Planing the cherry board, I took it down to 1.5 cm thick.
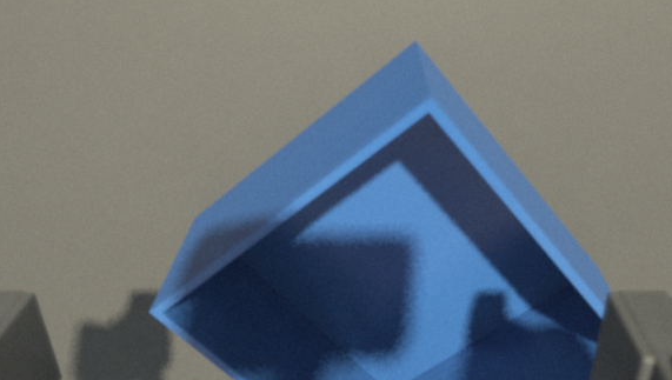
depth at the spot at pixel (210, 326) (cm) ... 16
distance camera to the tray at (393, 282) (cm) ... 19
